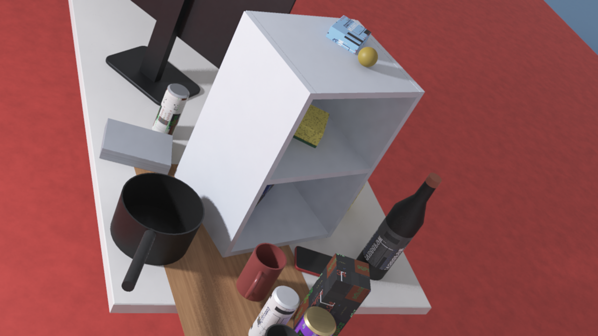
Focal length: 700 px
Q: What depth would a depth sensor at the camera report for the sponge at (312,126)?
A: Approximately 4.9 ft.
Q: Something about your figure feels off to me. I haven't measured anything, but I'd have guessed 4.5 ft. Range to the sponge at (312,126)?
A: It's roughly 4.9 ft from the lens.
